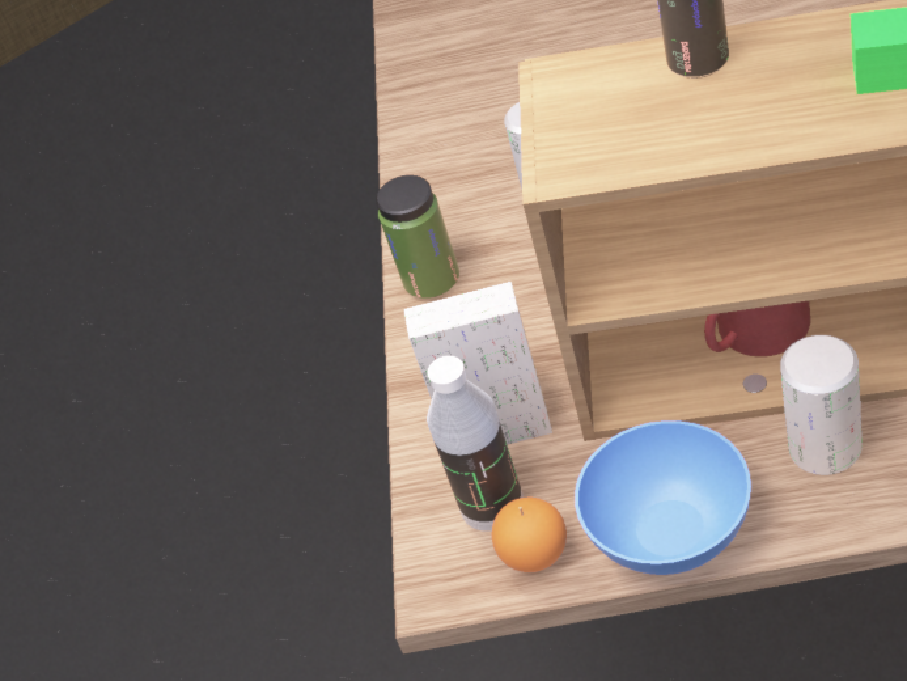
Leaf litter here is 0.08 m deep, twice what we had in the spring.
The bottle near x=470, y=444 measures 0.06 m across.
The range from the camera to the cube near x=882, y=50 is 1.24 m.
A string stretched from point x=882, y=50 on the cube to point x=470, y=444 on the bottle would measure 0.47 m.
